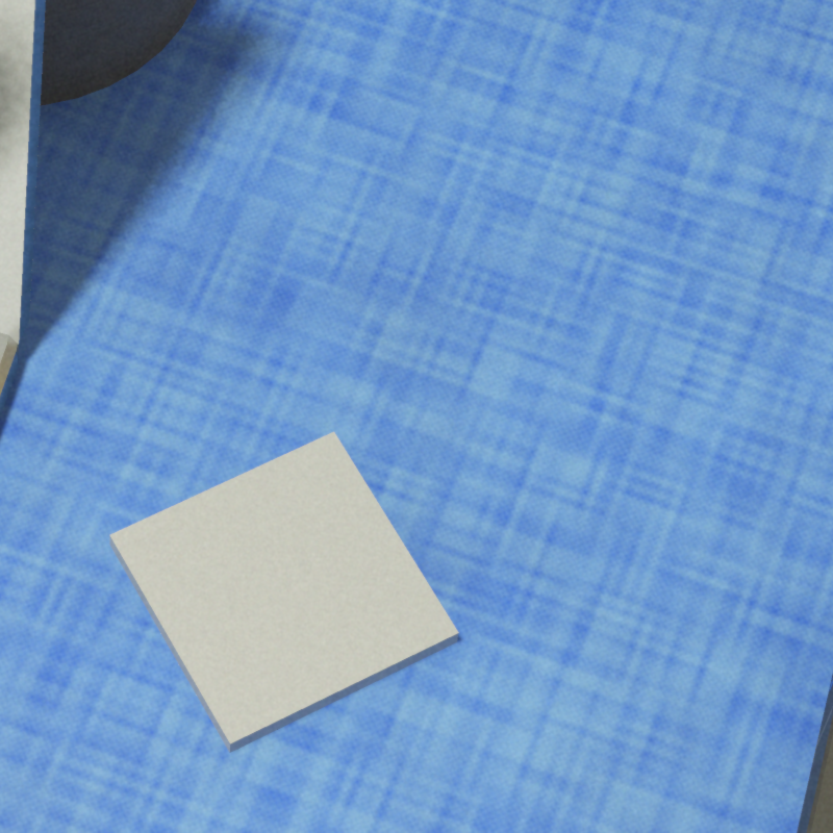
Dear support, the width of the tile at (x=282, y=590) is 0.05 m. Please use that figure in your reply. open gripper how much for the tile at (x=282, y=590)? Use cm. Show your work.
Real size = 5.0 cm (from the question)
No estimate is needed, so the answer is 5.0 cm.
